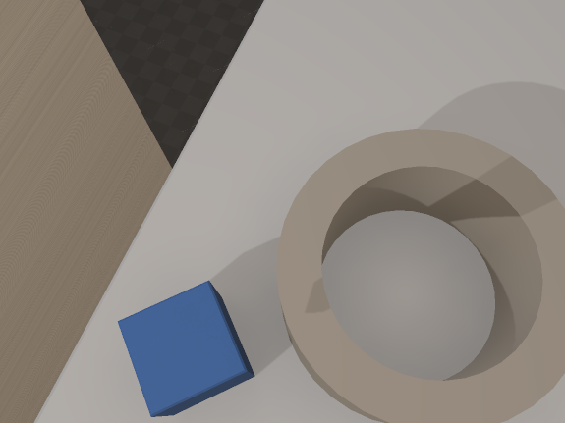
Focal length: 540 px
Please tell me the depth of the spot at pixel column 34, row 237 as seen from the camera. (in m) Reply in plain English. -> Looks like 0.725 m.
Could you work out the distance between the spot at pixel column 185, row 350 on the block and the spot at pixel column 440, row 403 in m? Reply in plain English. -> About 0.088 m.
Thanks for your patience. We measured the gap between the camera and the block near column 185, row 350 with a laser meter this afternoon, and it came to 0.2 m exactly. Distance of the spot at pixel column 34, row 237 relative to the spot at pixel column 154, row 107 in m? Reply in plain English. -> 0.542 m
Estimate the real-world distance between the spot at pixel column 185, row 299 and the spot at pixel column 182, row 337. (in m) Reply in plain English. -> Straight line: 0.014 m.
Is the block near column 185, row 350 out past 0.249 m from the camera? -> nope
